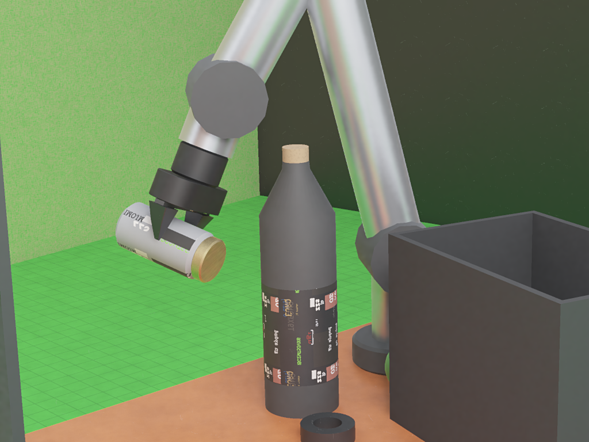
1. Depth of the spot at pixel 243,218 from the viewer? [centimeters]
roughly 496 centimeters
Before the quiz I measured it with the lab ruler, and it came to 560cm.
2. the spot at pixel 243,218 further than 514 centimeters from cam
yes
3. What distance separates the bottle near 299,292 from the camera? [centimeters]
roughly 160 centimeters
